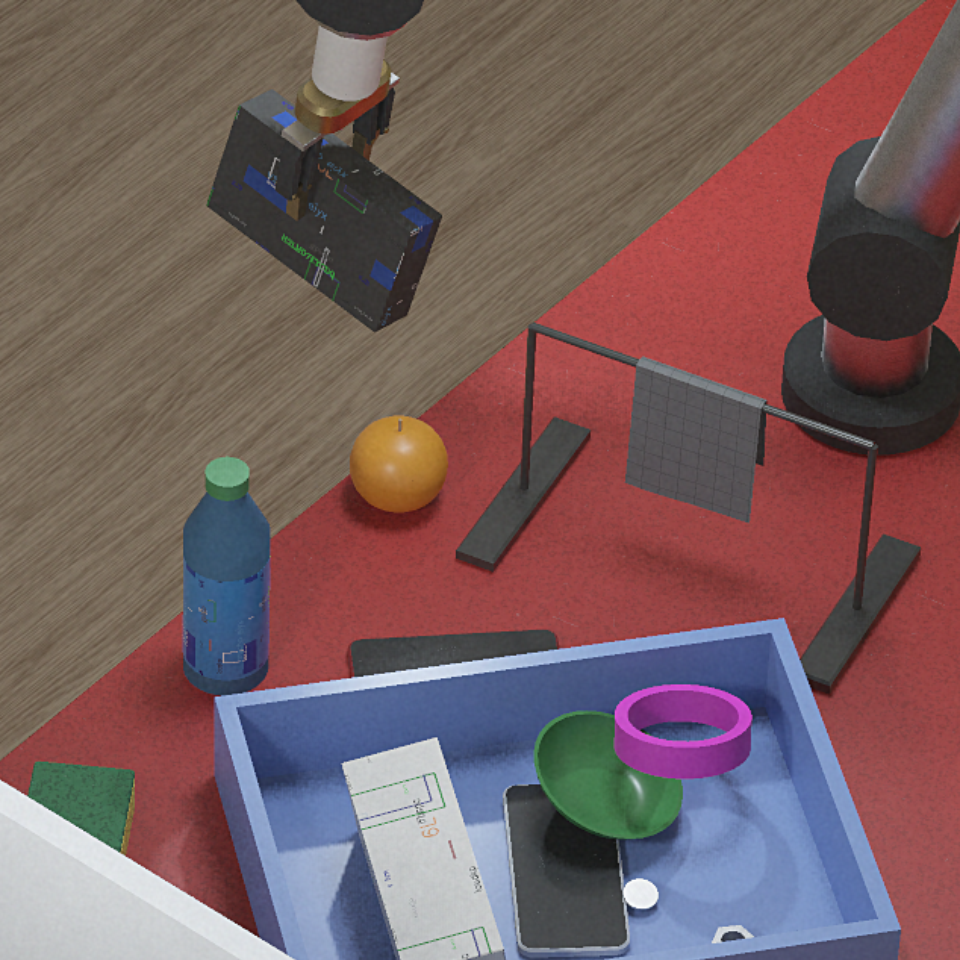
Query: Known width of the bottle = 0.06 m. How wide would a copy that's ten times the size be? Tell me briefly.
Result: Going by the figure you gave, it's 0.6 m.
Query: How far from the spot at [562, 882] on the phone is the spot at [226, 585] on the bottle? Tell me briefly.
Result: Straight line: 0.32 m.
